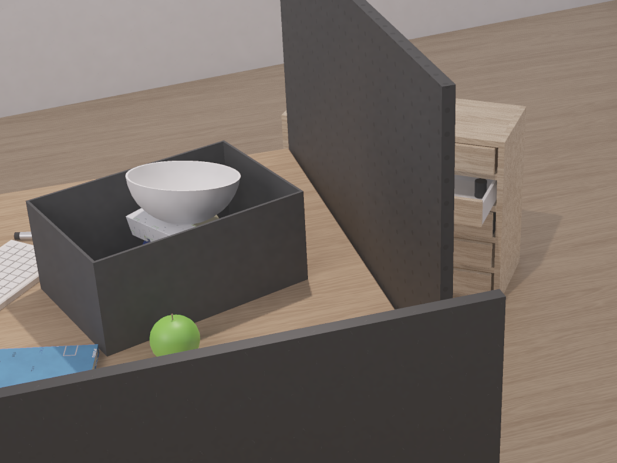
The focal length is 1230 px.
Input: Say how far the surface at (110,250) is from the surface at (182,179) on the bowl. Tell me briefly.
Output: About 0.6 ft, straight-line.
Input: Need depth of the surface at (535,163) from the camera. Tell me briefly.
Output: Depth: 14.5 ft.
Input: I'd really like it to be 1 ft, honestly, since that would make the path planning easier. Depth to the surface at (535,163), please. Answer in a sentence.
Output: It's roughly 14.5 ft from the lens.
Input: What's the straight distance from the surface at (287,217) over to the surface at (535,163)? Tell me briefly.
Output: roughly 8.3 ft
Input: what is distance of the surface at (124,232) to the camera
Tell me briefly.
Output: Close to 7.2 ft.
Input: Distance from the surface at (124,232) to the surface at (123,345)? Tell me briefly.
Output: Around 1 ft.
